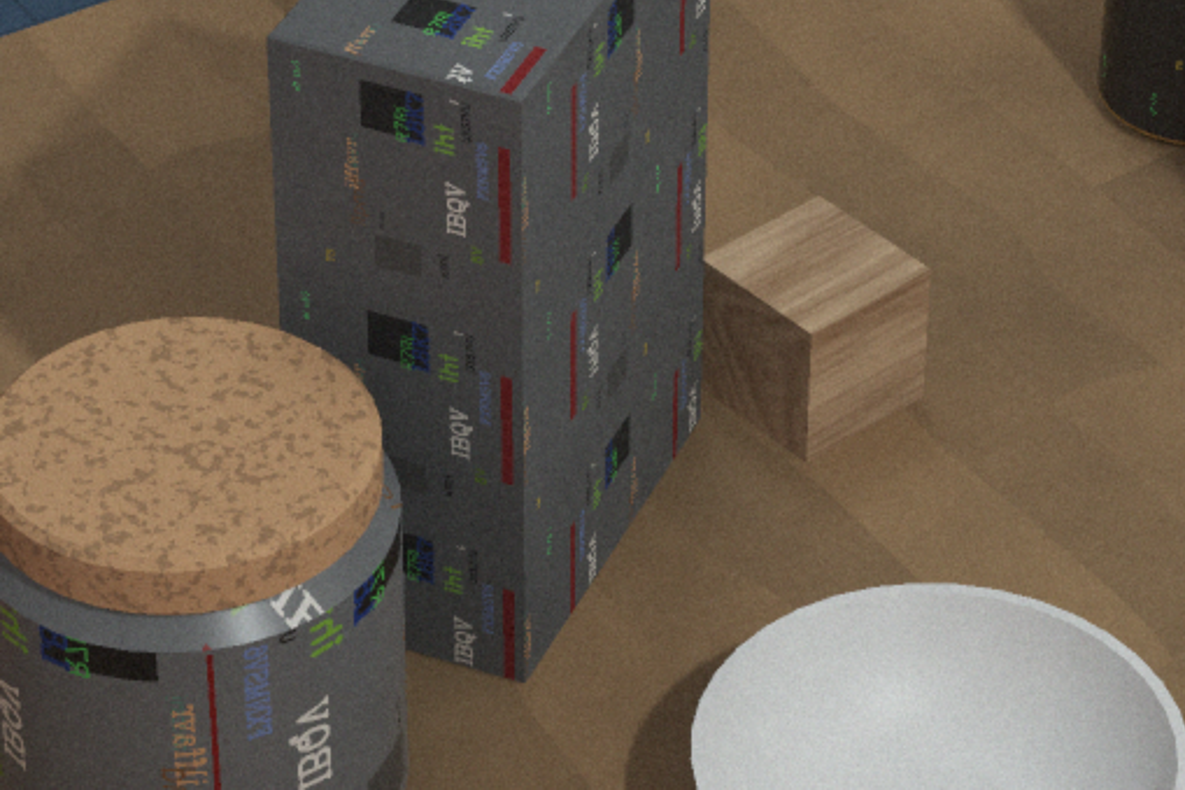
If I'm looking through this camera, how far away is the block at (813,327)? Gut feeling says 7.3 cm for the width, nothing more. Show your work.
True size ≈ 6.4 cm
Edge pixels: (701, 387), (925, 268)
Size in the image = sqrt((925 - 701)^2 + (387 - 268)^2) = 254 px
Focal length ≈ 4510 px
Distance from the camera = focal length * true size / size in the image = 4510 * 6.4 / 254 = 113.6 cm
